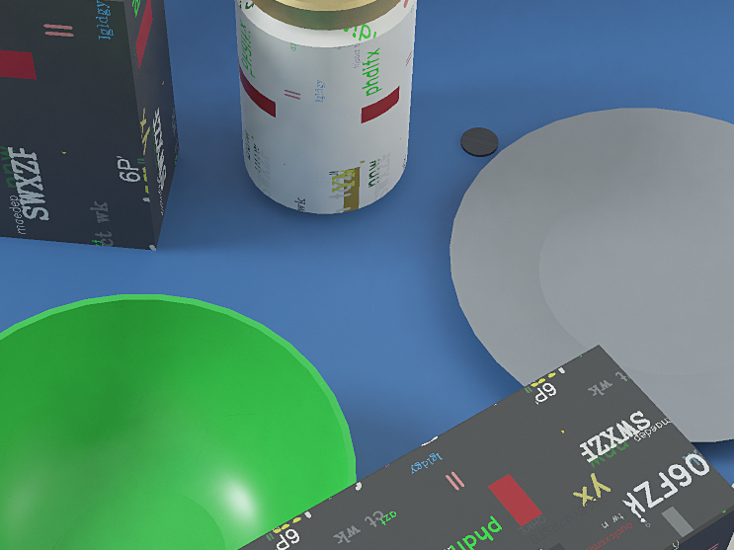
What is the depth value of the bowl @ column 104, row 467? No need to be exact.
Around 69 cm.

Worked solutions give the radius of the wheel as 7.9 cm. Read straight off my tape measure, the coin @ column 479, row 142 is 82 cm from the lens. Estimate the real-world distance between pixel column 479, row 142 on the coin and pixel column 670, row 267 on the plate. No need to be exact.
Straight line: 12 cm.

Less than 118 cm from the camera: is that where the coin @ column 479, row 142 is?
yep

